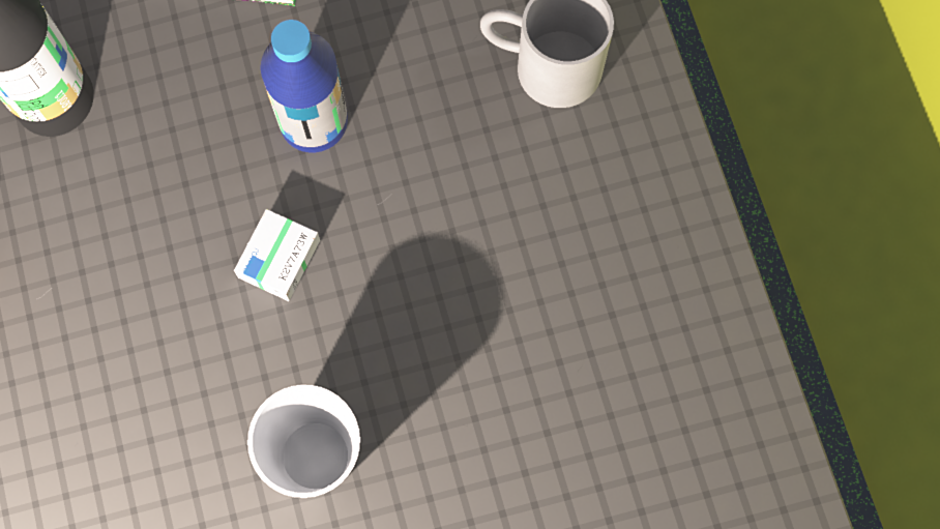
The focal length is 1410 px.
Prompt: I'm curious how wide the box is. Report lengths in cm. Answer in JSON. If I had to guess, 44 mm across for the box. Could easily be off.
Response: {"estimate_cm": 5.4}

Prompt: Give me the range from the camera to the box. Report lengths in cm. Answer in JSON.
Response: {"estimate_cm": 120.1}

